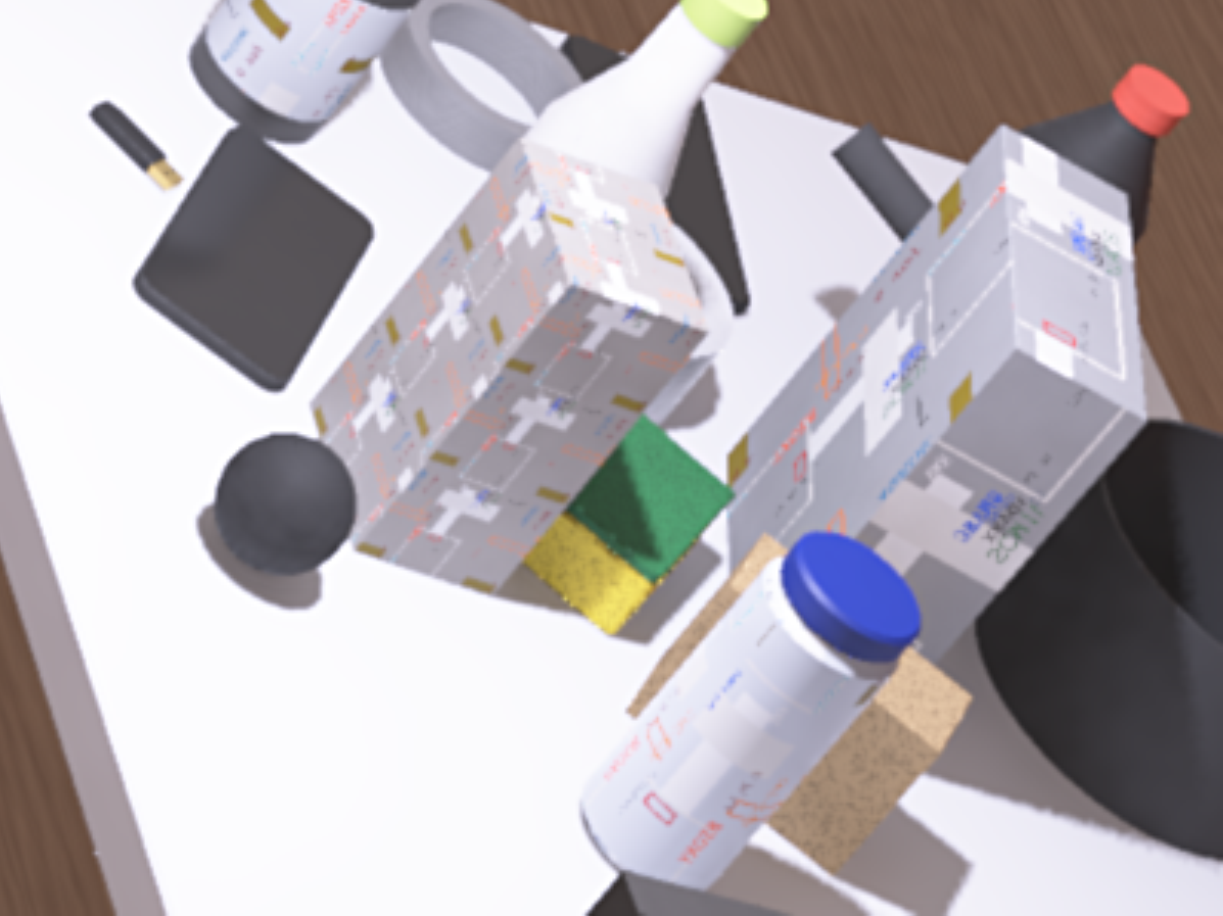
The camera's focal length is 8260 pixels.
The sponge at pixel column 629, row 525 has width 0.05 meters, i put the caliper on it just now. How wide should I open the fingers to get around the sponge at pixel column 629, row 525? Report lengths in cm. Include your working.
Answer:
Real size ≈ 5.0 cm (given)
Answer: 5.0 cm
